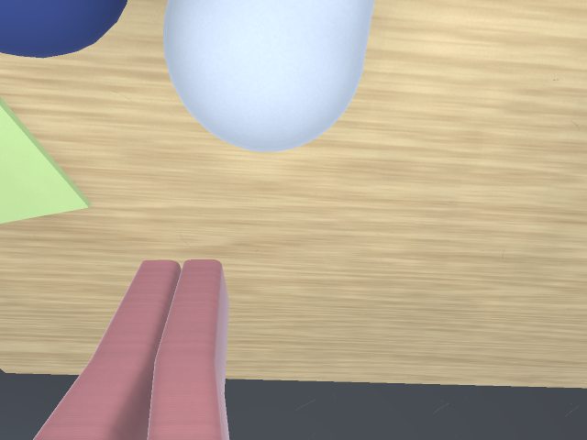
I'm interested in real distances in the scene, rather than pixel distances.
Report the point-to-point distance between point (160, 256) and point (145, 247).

1.1 centimeters

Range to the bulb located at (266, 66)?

Somewhere near 8.1 centimeters.

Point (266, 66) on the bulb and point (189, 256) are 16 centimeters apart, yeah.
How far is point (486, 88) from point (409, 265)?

11.6 centimeters

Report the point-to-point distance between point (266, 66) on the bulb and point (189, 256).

From what you told me, 16 centimeters.

